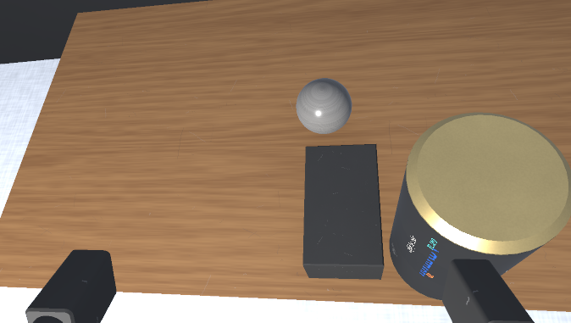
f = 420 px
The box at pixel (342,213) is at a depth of 26.7 centimeters.
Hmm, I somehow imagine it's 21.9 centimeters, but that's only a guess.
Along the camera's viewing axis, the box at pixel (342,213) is 26.7 centimeters out.
